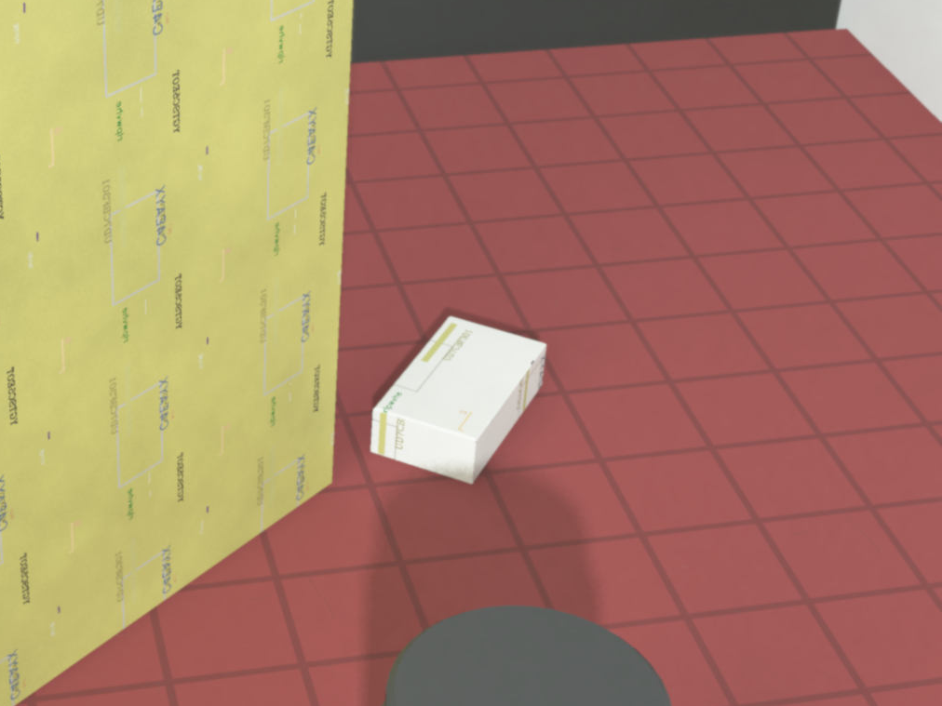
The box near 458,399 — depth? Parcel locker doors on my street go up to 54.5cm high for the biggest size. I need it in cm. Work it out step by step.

Physical size ≈ 4.8 cm
Endpoints: (411, 364), (507, 432)
Size in pixels = √((507 − 411)² + (432 − 364)²) = 118 px
Focal length ≈ 1980 px
Depth = focal length × physical size ÷ size in pixels = 1980 × 4.8 ÷ 118 = 80.5 cm
